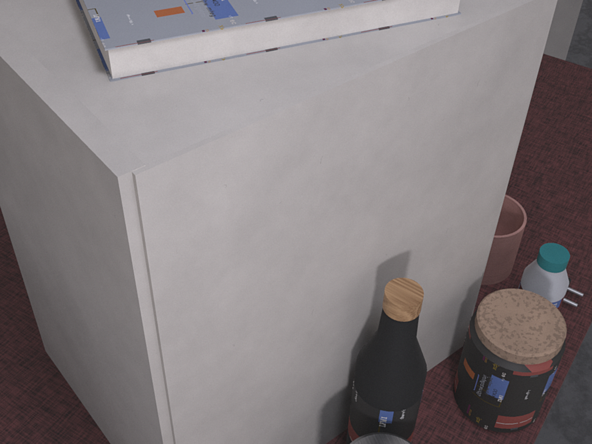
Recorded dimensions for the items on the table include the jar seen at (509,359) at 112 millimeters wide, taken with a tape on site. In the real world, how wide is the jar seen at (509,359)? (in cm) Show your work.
Real span = 11.2 cm (from the question)
No estimate is needed, so the answer is 11.2 cm.
